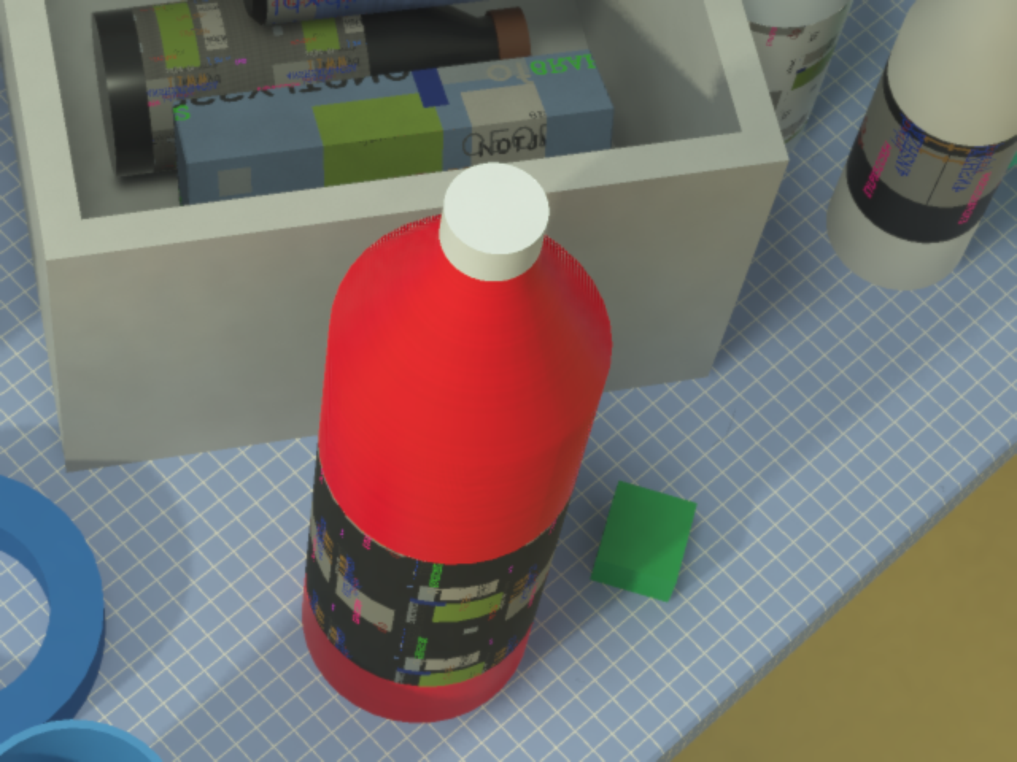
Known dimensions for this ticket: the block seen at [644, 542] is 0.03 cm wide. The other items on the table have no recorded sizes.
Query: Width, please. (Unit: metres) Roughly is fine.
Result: About 0.03 metres, going by the photo. Is 0.03 cm a typo?
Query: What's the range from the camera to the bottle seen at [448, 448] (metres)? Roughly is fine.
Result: Close to 0.82 metres.
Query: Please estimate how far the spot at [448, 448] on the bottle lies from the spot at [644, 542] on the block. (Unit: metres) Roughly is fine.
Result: About 0.24 metres apart.
